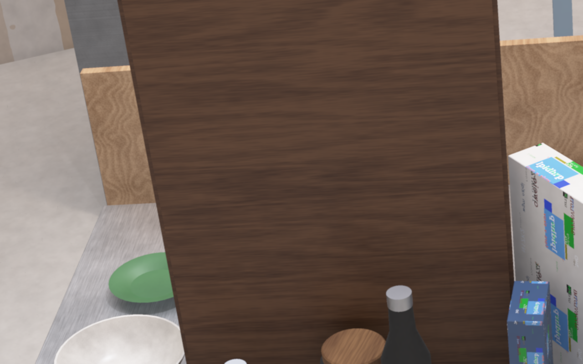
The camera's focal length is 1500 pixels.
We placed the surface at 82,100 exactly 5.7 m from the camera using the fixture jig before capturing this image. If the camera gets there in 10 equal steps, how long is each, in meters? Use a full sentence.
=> That comes to 0.57 m.
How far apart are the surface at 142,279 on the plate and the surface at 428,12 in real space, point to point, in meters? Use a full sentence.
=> The direct distance between the surface at 142,279 on the plate and the surface at 428,12 works out to 0.89 m.
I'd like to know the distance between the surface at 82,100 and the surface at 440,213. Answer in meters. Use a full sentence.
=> The segment joining the surface at 82,100 and the surface at 440,213 has a length of 3.73 m.
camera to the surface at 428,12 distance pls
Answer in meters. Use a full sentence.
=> Relative to the camera, the surface at 428,12 sits at a depth of 1.98 m.
